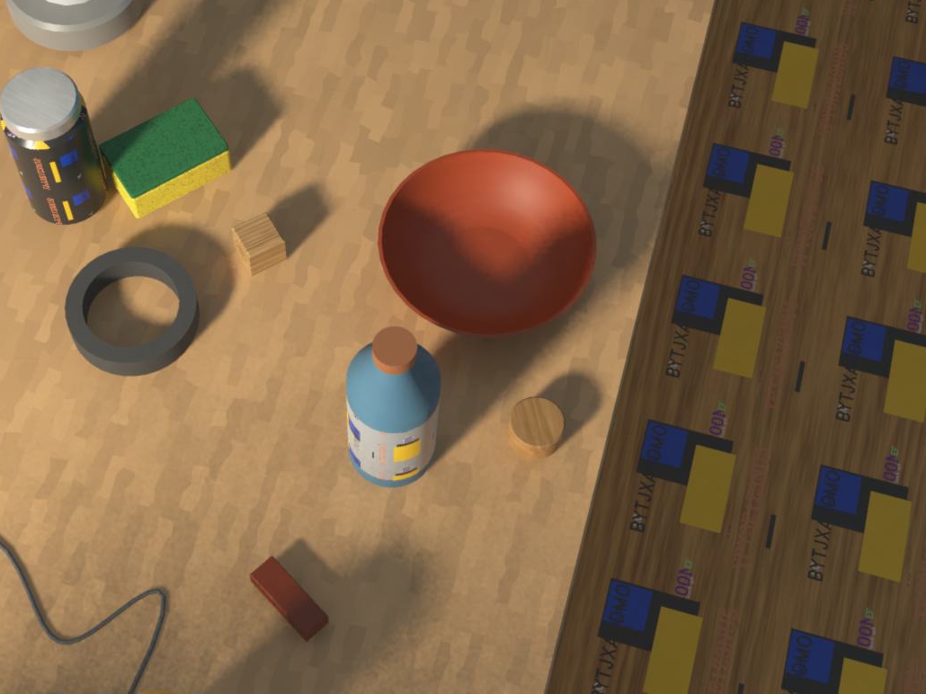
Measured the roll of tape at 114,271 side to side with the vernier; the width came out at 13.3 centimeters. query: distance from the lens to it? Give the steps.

Real size ≈ 13.3 cm (given)
Opposite edges: (70, 332), (195, 290)
Size in pixels = √((195 - 70)² + (332 - 290)²) = 132 px
Focal length ≈ 1560 px
Distance from the camera = focal length · real size / size in pixels = 1560 · 13.3 / 132 = 157.2 cm
